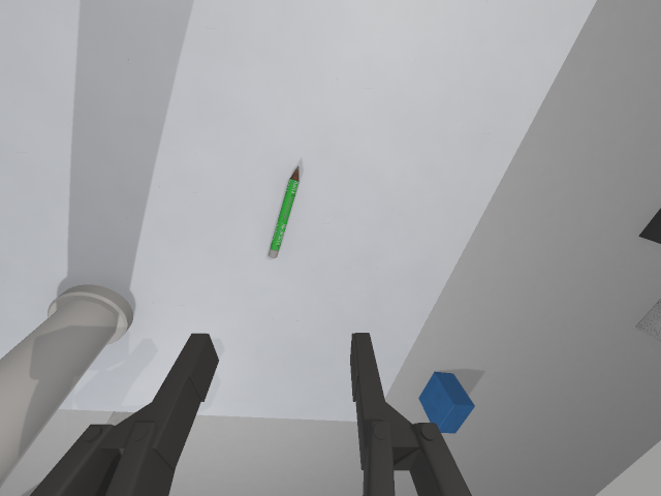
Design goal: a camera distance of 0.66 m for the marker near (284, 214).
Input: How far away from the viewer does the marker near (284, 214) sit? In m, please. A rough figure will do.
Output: About 0.35 m.
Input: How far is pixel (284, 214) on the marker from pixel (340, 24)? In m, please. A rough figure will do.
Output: About 0.21 m.
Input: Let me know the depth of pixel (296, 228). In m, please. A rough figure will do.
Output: About 0.37 m.
